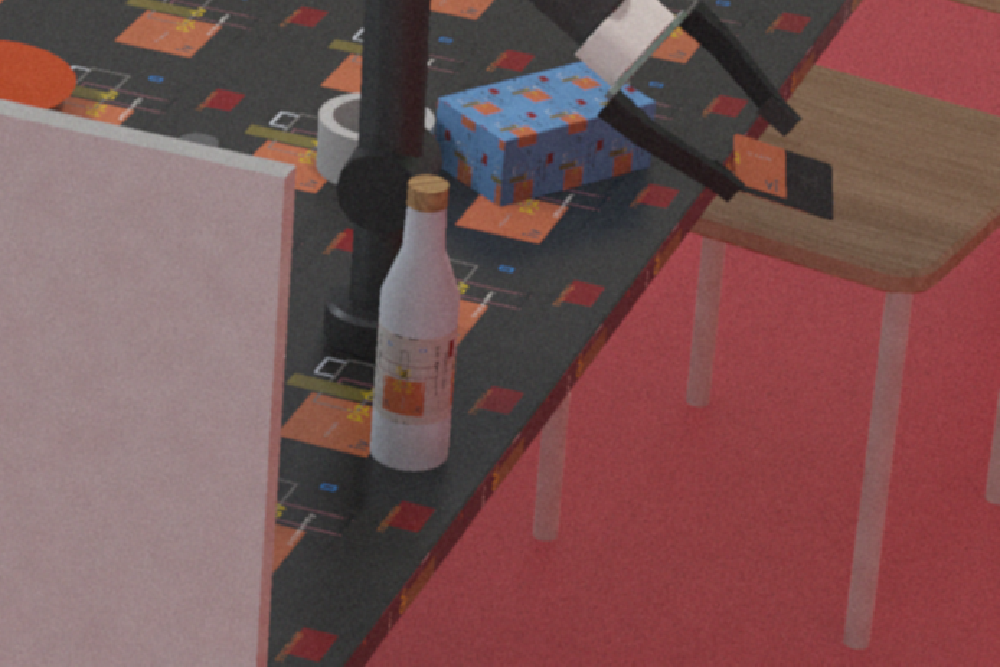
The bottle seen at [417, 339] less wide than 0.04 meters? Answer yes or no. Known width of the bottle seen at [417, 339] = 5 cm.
No.
